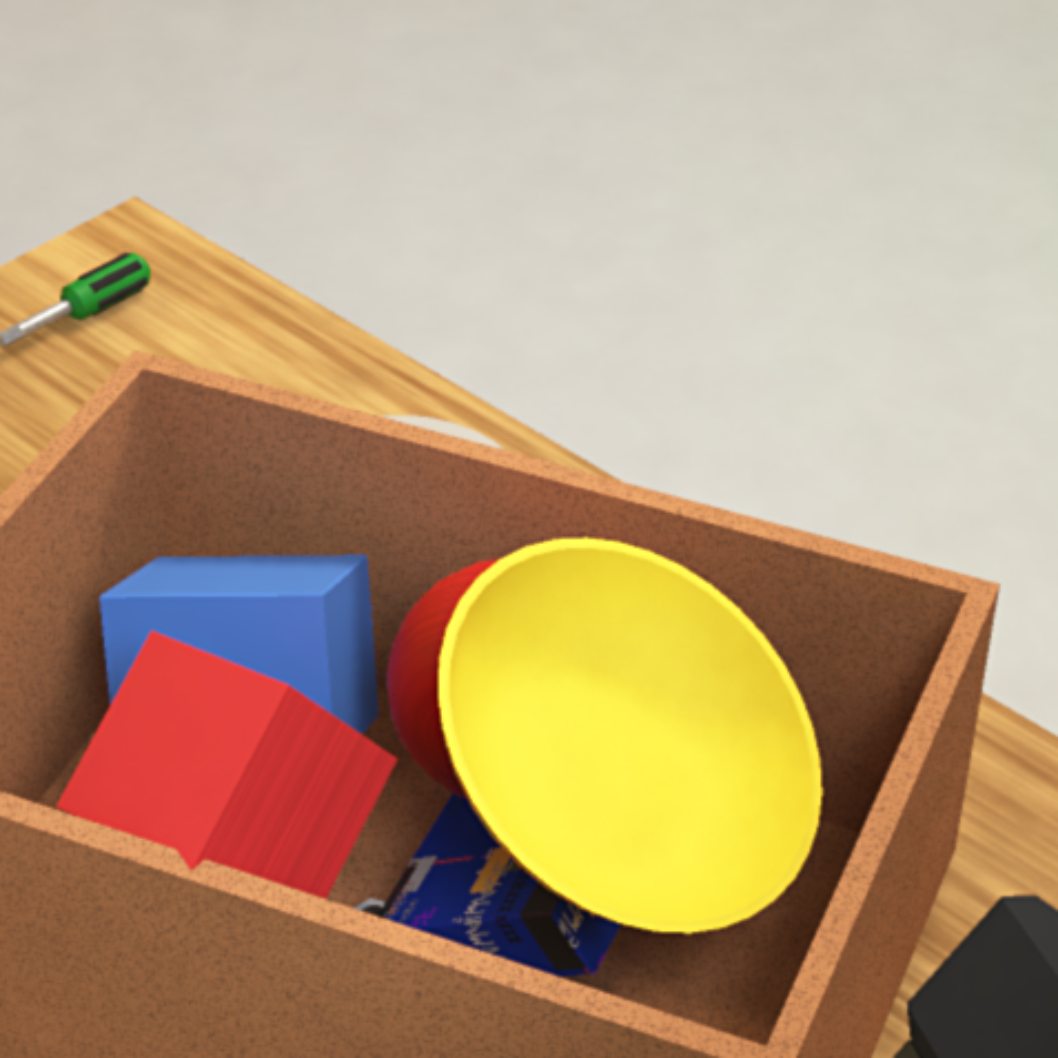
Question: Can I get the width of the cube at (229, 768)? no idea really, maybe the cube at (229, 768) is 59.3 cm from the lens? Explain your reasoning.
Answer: Depth ≈ 67.2 cm
Endpoints: (186, 862), (277, 682)
Size in pixels = √((277 − 186)² + (862 − 682)²) = 202 px
Focal length ≈ 2480 px
Real size = depth × size in pixels / focal length = 67.2 × 202 / 2480 = 5.5 cm
